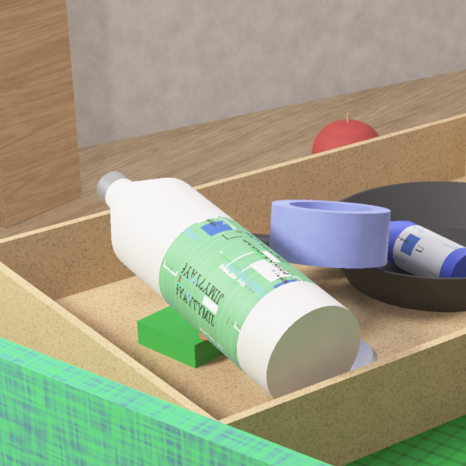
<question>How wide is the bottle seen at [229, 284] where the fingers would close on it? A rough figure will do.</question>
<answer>9 cm.</answer>
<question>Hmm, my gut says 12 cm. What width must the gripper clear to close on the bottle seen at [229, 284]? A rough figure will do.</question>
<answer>9 cm.</answer>
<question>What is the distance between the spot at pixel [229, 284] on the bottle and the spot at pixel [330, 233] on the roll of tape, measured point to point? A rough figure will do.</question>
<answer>17 cm.</answer>
